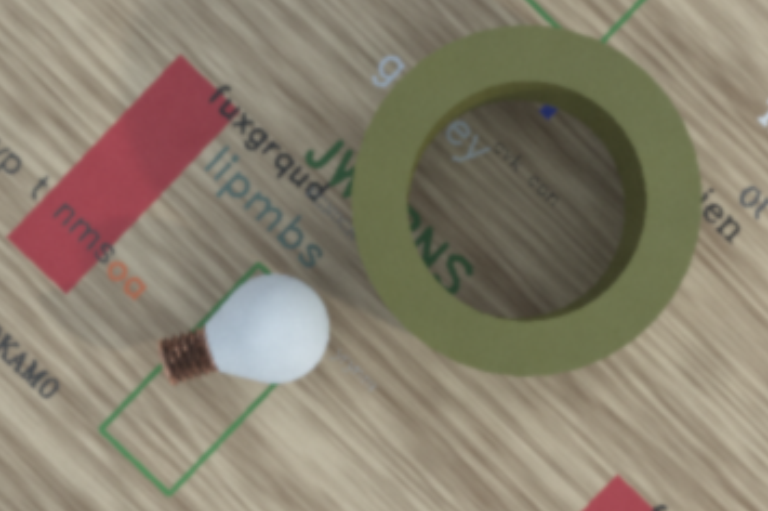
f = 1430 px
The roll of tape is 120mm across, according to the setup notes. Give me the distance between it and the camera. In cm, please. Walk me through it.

Real size = 12.0 cm (as stated)
Endpoints: (352, 212), (700, 189)
Apparent size = √((700 − 352)² + (212 − 189)²) = 349 px
Depth = focal length × real size / apparent size = 1430 × 12.0 / 349 = 49.2 cm
